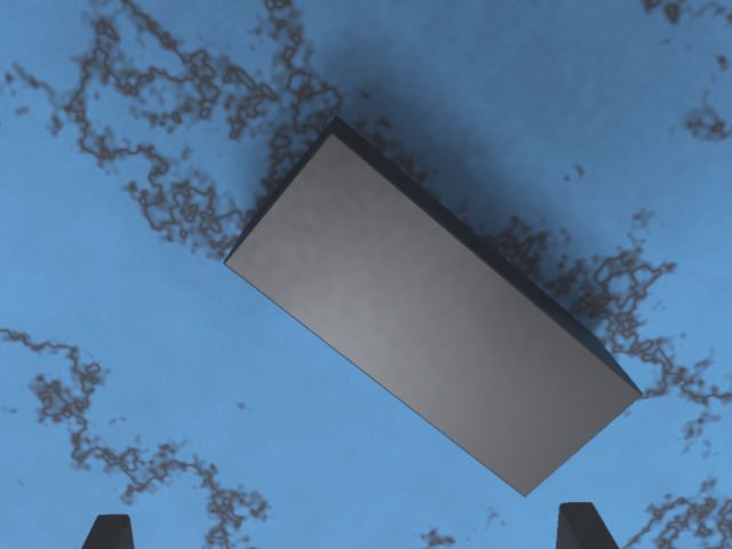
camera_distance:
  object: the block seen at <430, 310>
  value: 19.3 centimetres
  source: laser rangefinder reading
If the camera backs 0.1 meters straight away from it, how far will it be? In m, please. 0.293
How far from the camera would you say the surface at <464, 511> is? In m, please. 0.267
